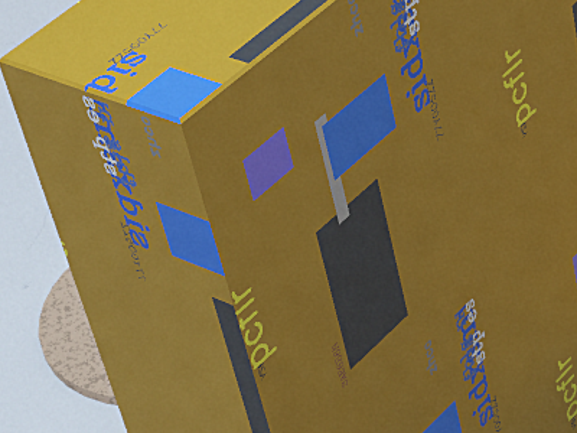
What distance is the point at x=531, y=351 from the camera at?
approximately 585 mm
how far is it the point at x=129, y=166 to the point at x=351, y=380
approximately 87 mm
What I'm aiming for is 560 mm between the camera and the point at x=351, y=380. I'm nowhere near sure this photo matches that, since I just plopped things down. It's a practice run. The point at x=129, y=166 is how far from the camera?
approximately 477 mm
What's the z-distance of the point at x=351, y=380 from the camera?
approximately 524 mm
